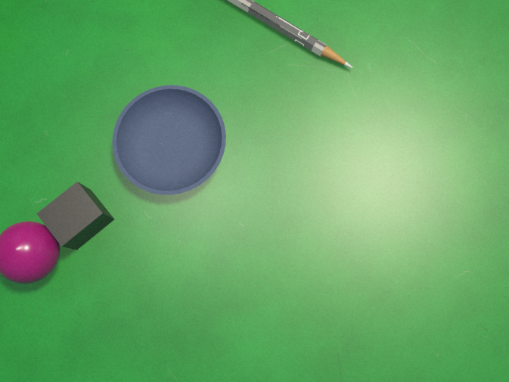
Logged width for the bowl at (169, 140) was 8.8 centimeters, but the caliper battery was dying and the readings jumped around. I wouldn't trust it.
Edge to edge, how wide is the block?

3.8 centimeters

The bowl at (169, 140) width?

8.2 centimeters

